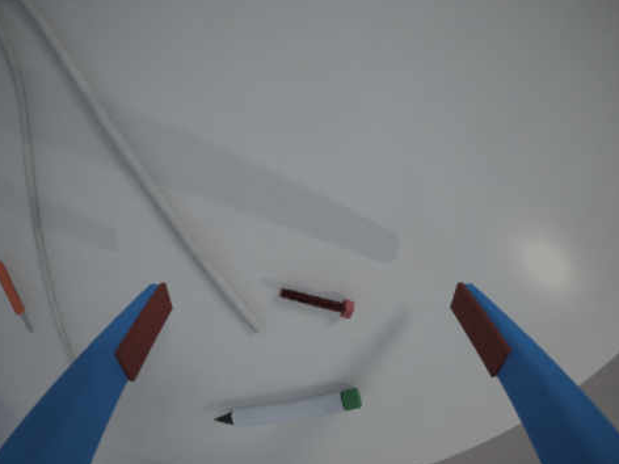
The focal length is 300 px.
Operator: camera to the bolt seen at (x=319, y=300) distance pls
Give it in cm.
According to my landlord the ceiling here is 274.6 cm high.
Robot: 12.3cm.
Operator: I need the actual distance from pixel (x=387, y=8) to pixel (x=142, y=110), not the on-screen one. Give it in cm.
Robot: 10.1cm.
